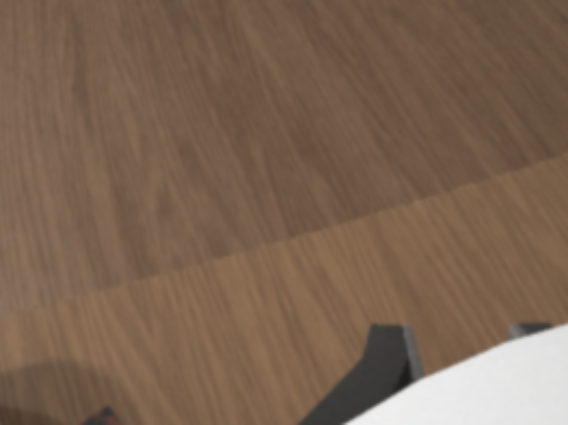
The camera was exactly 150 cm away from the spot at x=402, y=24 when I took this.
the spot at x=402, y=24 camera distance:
150 cm
